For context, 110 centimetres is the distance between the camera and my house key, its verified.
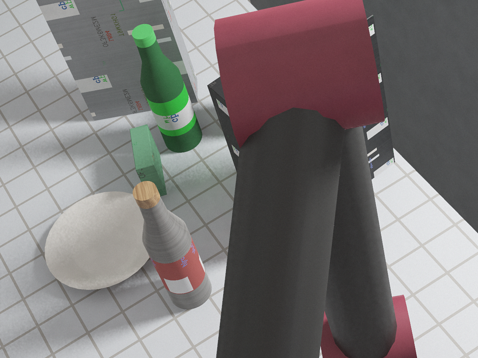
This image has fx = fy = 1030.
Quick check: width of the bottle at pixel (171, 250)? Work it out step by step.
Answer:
Distance ≈ 132.0 cm
Opposite edges: (148, 254), (190, 234)
Size in the image = √((190 − 148)² + (254 − 234)²) = 47 px
Physical size = distance × size in the image / focal length = 132.0 × 47 / 1030 = 6.0 cm
